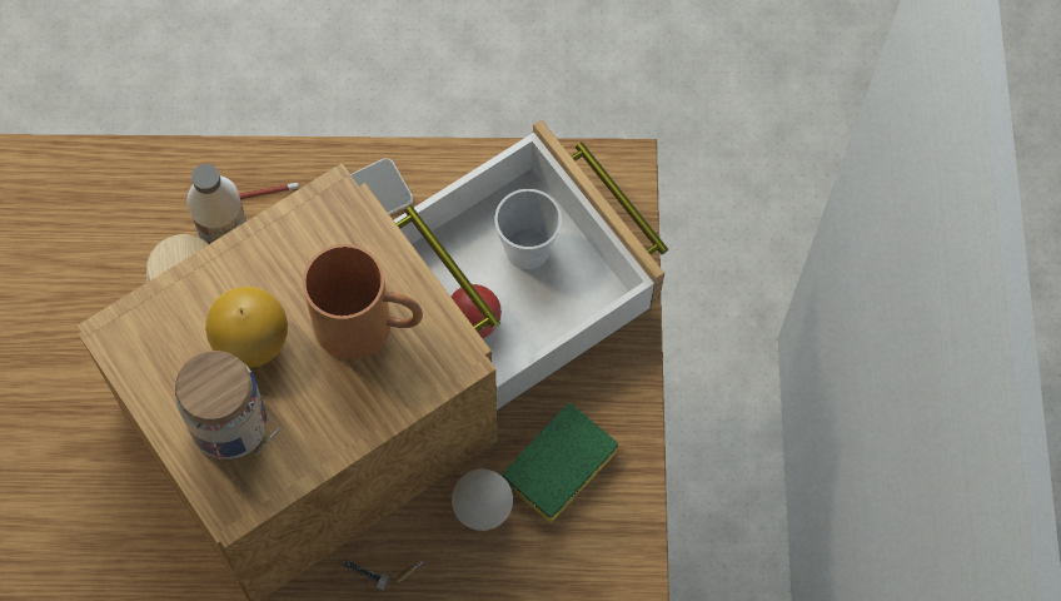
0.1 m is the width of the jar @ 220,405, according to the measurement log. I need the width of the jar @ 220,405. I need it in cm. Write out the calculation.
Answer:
Actual size = 10.0 cm (given)
So the width is 10.0 cm.
